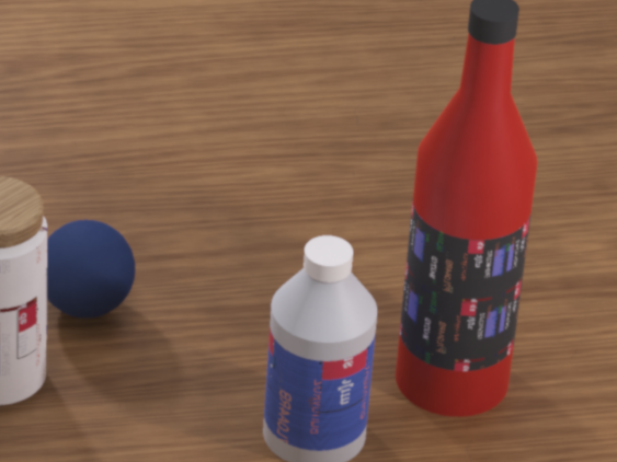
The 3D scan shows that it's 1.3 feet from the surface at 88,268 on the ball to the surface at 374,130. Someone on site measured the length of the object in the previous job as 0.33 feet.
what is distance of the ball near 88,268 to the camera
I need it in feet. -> 8.5 feet
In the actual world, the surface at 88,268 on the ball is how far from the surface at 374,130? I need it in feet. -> 1.3 feet
